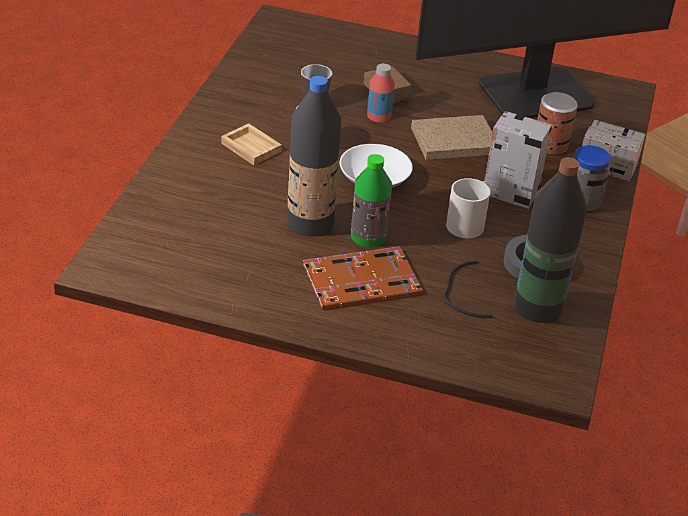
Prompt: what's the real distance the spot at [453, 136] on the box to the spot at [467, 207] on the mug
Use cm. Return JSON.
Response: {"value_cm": 31}

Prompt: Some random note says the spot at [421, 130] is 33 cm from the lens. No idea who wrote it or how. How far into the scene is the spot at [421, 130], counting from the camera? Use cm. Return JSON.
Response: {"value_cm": 259}

